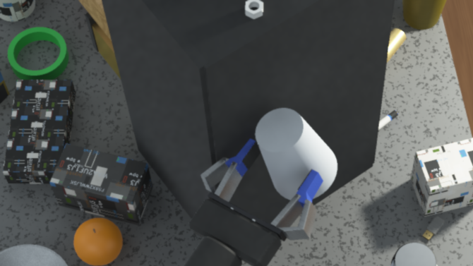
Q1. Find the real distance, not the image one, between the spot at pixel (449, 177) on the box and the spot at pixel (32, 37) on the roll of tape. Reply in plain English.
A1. Looks like 2.4 feet.

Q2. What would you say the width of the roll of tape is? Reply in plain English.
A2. Probably around 0.3 feet.

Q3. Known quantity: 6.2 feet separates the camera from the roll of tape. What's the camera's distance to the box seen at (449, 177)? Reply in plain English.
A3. The depth is 5.5 feet.

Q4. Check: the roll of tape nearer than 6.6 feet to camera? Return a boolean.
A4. true

